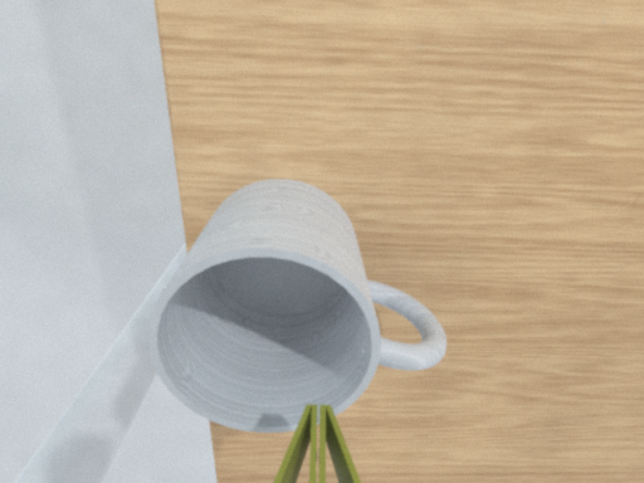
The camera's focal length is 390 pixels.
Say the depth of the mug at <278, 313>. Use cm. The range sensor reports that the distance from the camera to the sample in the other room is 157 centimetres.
20.8 cm

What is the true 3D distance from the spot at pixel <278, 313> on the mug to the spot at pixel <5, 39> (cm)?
114.6 cm

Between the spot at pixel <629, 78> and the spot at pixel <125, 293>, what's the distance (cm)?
131.7 cm

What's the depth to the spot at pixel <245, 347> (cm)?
17.9 cm

